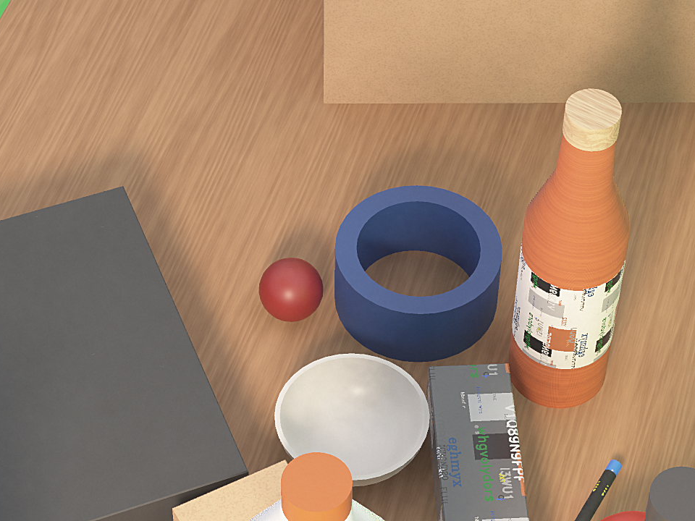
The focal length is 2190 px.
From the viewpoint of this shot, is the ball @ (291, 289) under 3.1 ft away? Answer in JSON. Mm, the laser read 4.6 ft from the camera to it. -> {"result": false}
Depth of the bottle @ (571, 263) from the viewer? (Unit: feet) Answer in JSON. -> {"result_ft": 4.2}
